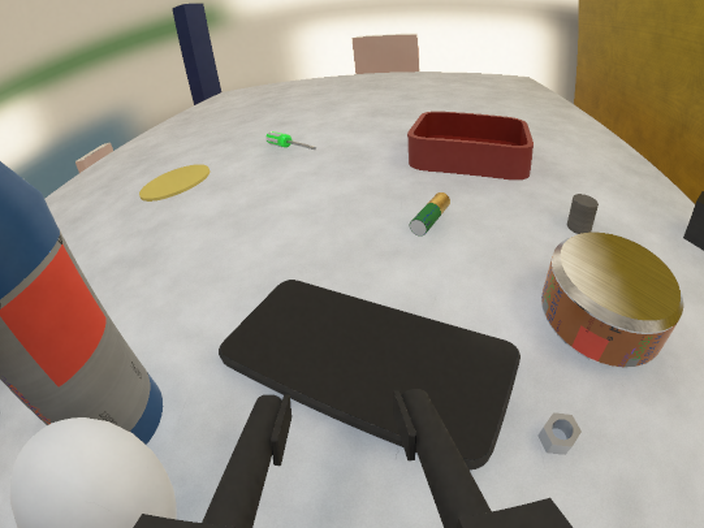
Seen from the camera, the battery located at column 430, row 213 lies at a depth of 10.5 inches.
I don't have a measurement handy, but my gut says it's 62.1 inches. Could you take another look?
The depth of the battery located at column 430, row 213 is 10.5 inches.
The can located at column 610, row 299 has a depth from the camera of 5.8 inches.
